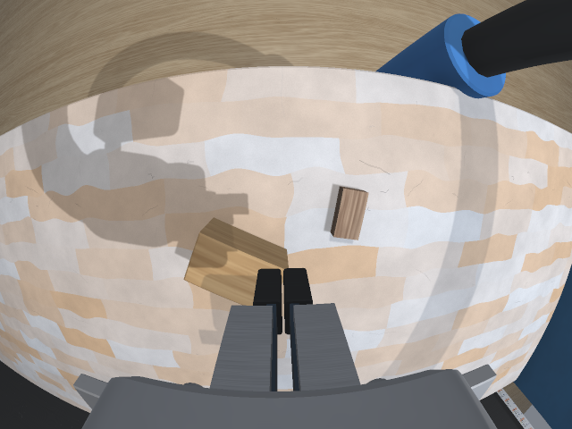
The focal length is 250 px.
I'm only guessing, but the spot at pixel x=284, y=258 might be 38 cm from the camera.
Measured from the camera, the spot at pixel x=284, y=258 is 19 cm away.
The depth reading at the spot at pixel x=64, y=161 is 18 cm.
